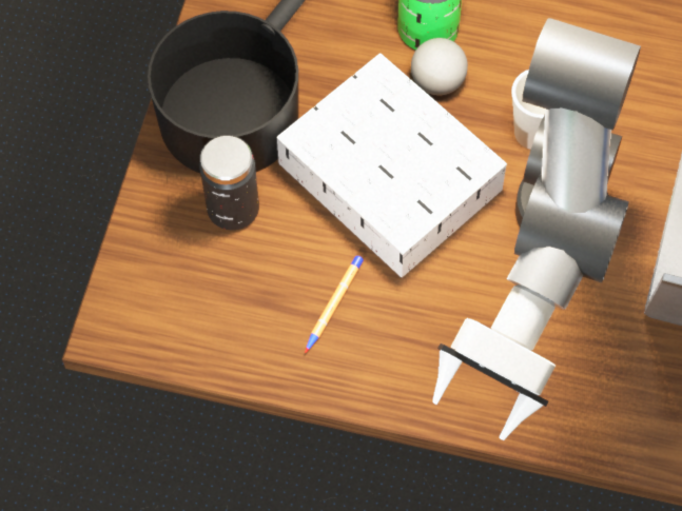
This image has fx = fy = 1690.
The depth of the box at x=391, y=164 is 1.89 meters.
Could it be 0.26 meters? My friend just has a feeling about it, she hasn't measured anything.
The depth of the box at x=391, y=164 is 1.89 meters.
